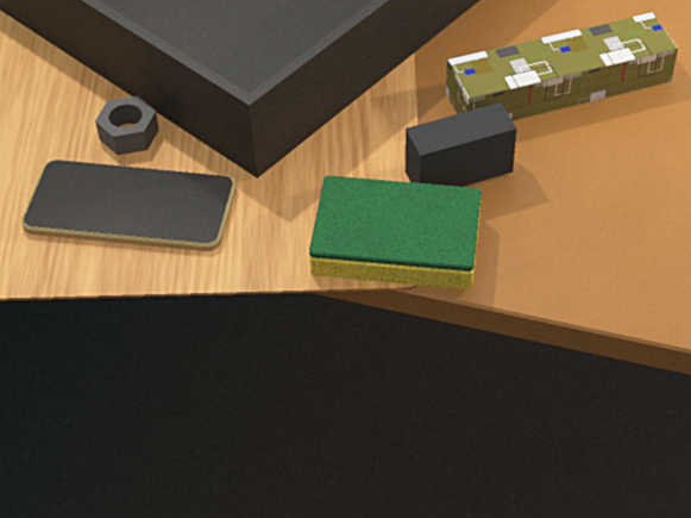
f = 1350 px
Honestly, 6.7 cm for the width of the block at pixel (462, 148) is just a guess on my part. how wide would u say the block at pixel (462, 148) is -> roughly 5.3 cm
